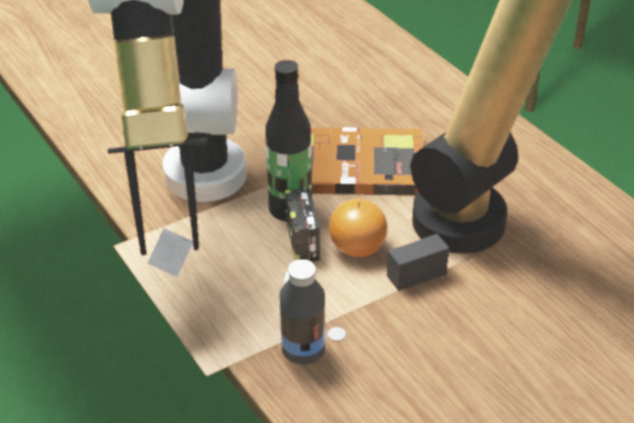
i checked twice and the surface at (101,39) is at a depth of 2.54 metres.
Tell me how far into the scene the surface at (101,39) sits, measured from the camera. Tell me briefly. The stated value is 2.54 metres.
